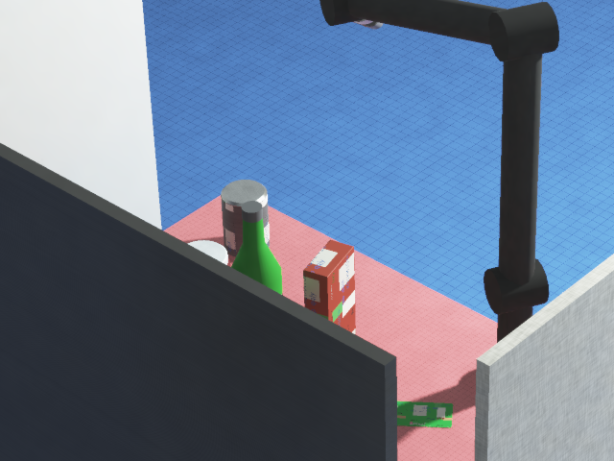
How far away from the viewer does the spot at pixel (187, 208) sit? ~16 ft
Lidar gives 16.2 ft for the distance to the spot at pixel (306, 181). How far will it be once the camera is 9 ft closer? 7.2 ft
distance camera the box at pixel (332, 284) ~10.2 ft
